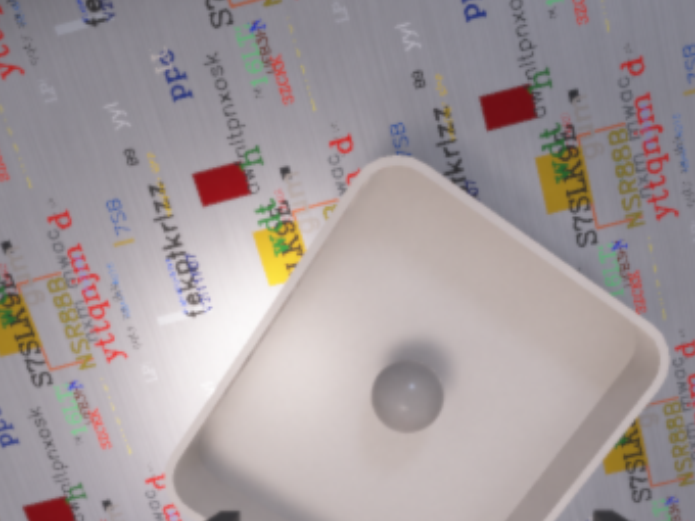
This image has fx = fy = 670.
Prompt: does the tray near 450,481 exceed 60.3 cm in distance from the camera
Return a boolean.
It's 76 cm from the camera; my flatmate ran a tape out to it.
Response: true

